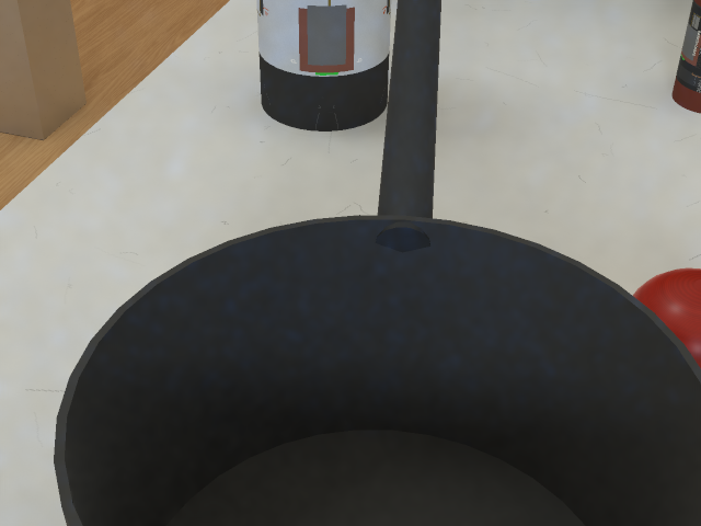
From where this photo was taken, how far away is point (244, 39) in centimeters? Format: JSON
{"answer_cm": 78.5}
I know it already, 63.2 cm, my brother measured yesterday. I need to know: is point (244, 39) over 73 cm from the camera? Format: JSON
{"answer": false}
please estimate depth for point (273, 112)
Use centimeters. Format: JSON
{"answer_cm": 54.8}
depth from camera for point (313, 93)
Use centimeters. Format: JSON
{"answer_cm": 52.8}
